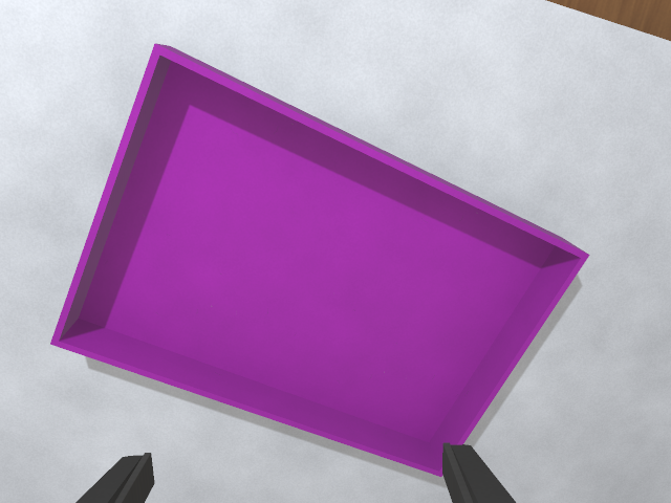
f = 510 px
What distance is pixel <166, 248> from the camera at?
It's 7.6 inches away.

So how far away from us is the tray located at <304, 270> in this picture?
It's roughly 7.9 inches from the lens.

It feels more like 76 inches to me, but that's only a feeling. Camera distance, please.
Looks like 7.9 inches.

